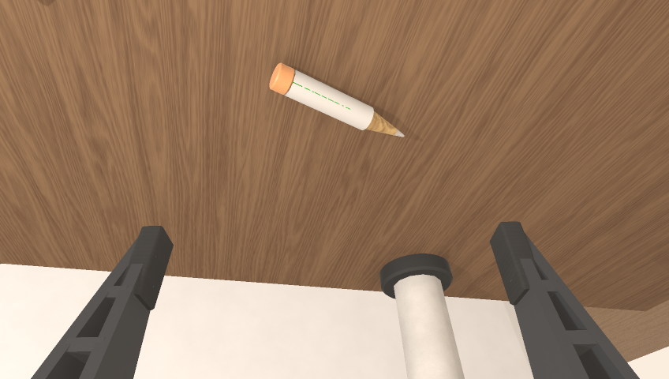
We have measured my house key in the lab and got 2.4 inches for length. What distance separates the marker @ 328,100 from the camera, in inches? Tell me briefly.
I'd say 10.5 inches.
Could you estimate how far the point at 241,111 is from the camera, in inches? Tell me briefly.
It's 11.5 inches away.
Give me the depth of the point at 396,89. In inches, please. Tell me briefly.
The camera is 11.1 inches from the point at 396,89.
